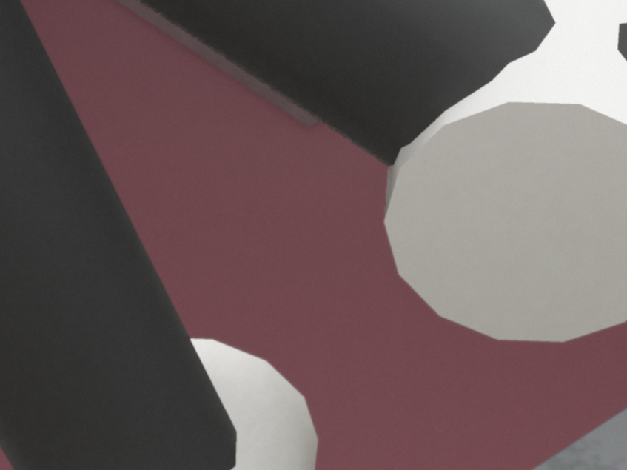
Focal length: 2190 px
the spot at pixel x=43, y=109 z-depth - 548 mm
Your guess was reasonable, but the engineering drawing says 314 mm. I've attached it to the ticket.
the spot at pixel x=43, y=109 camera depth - 314 mm
